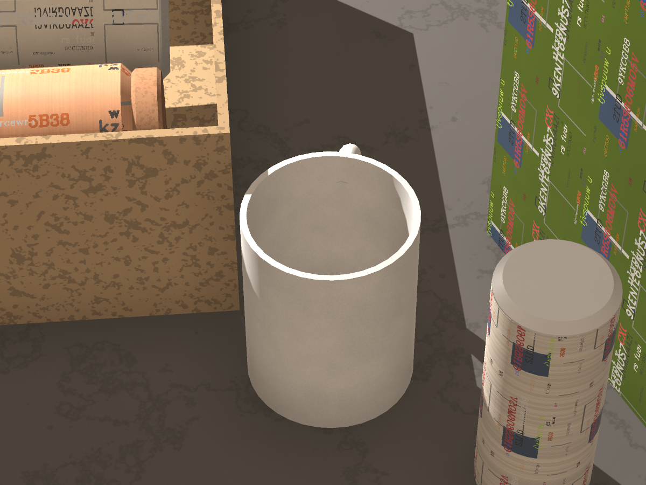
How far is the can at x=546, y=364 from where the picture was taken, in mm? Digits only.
719
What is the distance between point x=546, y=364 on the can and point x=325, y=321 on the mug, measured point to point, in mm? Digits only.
111
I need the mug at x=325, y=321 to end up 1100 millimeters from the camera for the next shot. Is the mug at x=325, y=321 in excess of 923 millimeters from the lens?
No
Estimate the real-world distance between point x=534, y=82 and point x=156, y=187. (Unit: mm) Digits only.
181
